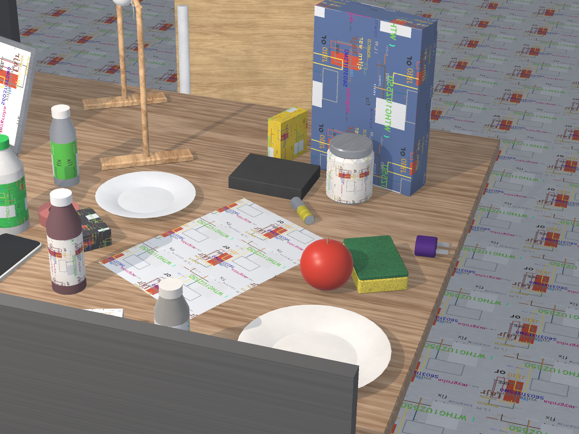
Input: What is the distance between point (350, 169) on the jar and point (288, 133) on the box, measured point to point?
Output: ~19 cm
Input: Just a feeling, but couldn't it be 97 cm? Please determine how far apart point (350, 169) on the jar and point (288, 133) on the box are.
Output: ~19 cm
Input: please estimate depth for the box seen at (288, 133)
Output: ~201 cm
